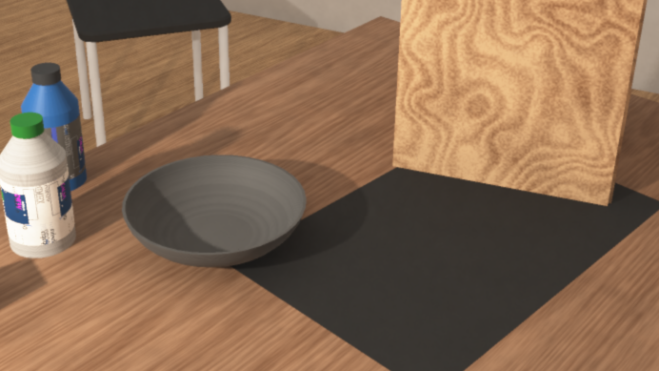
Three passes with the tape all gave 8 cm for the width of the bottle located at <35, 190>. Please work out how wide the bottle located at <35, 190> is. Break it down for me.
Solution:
Actual size = 8.0 cm (from the question)
Answer: 8.0 cm
